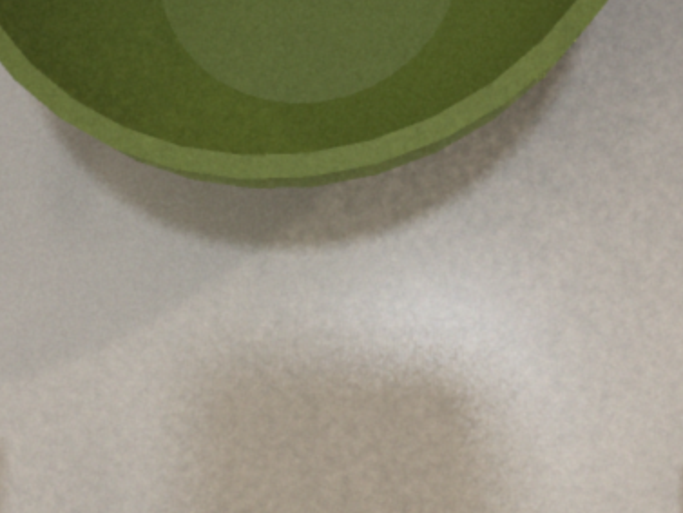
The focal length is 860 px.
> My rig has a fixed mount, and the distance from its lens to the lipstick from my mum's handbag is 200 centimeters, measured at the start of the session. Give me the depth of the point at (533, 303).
Roughly 13.9 centimeters.
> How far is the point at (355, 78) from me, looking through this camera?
Roughly 14.4 centimeters.
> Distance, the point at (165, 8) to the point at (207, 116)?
Roughly 2.5 centimeters.
